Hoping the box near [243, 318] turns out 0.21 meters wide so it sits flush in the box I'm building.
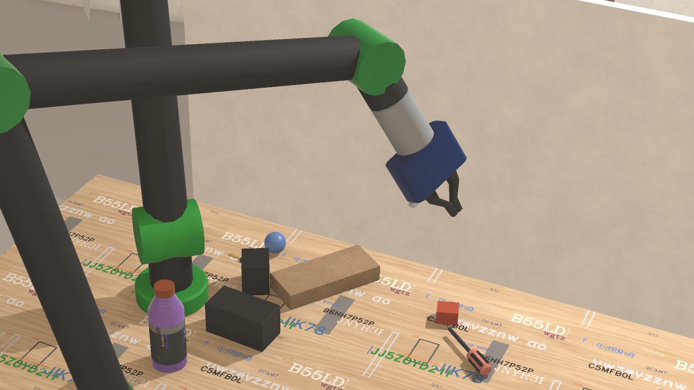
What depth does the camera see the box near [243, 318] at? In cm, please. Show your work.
Actual span ≈ 7.7 cm
Edges: (234, 341), (250, 295)
Span in the image = √((250 - 234)² + (341 - 295)²) = 49 px
Focal length ≈ 1300 px
Depth = focal length · actual span / span in the image = 1300 · 7.7 / 49 = 204.3 cm
